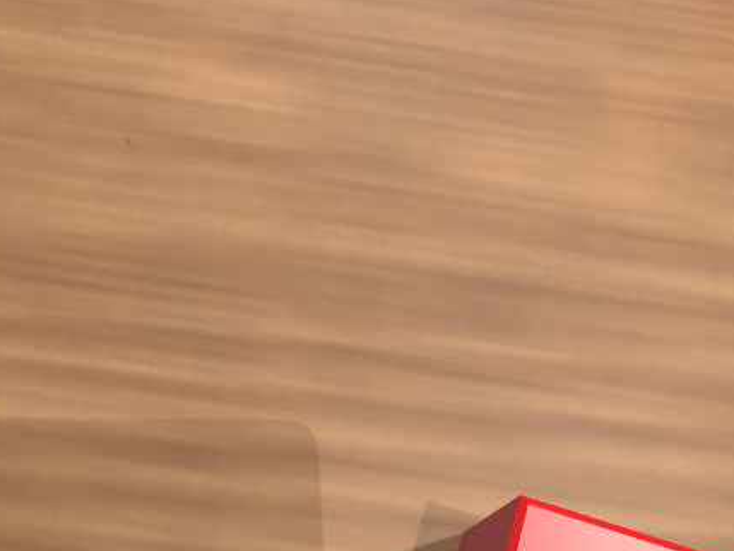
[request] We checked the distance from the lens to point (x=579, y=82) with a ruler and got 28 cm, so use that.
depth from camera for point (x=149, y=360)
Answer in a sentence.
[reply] The distance from the camera to point (x=149, y=360) is 24.8 cm.
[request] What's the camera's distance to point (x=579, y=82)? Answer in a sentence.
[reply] Point (x=579, y=82) is at a depth of 28 cm.
